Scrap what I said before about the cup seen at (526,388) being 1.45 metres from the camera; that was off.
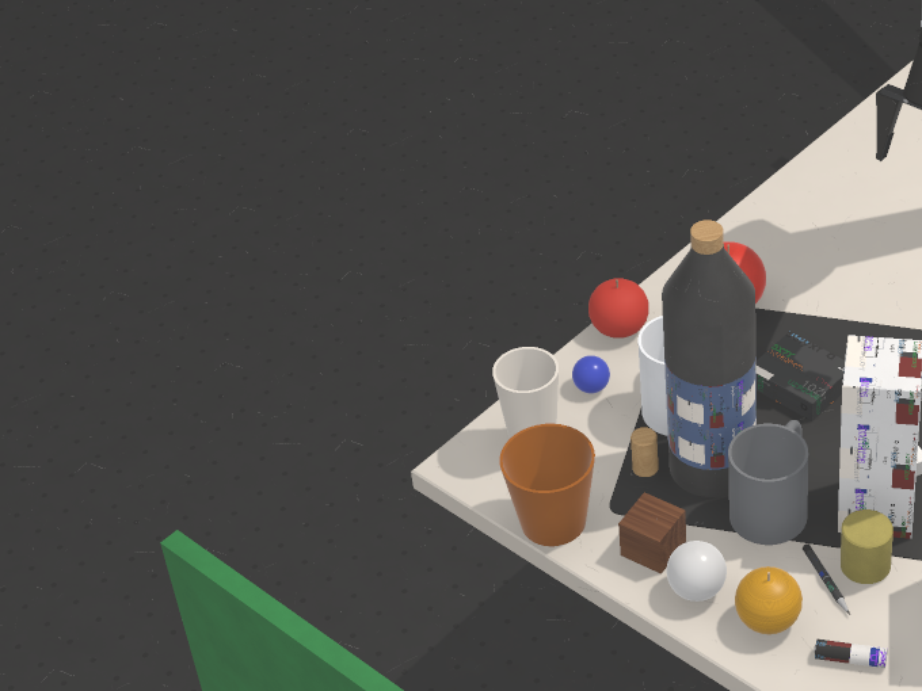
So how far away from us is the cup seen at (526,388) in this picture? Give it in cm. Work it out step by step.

True size ≈ 5.9 cm
Opposite edges: (499, 396), (557, 381)
Size in the image = √((557 - 499)² + (396 - 381)²) = 60 px
Focal length ≈ 2120 px
Depth = focal length · true size / size in the image = 2120 · 5.9 / 60 = 208.5 cm
